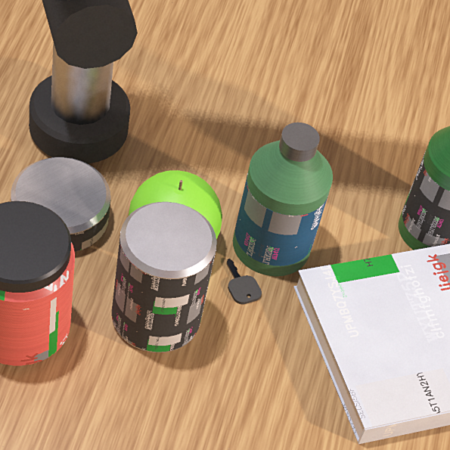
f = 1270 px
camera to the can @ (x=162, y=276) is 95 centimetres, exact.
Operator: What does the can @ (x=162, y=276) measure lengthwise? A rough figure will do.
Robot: 13 centimetres
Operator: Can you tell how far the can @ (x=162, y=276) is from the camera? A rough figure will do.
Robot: 95 centimetres
